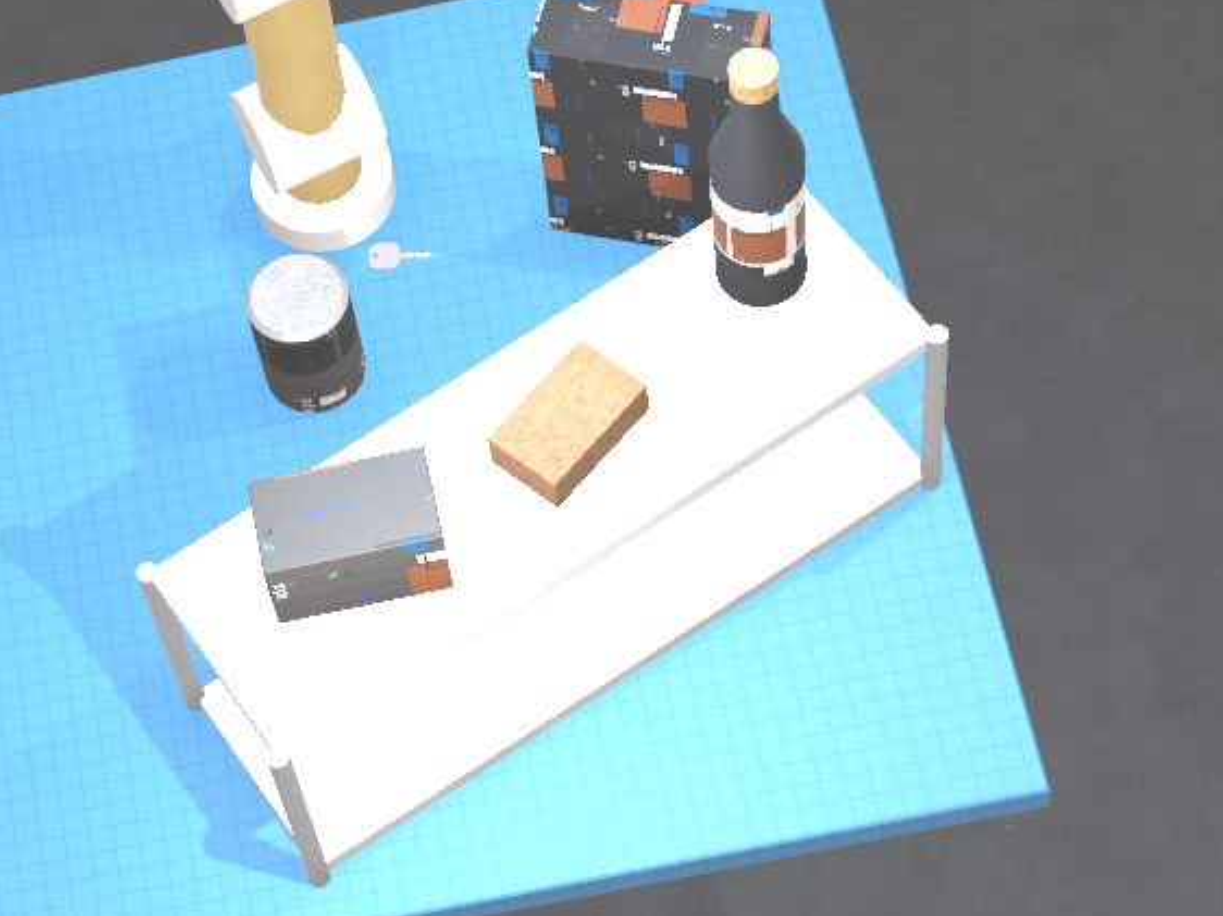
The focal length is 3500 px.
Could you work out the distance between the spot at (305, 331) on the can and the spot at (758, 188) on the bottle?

The segment joining the spot at (305, 331) on the can and the spot at (758, 188) on the bottle has a length of 1.3 ft.

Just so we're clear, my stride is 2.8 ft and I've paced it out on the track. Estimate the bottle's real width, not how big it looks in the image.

The physical width of the bottle comes out to 0.2 ft.

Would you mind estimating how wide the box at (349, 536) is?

The physical width of the box at (349, 536) comes out to 0.4 ft.

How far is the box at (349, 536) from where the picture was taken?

Relative to the camera, the box at (349, 536) sits at a depth of 7.2 ft.

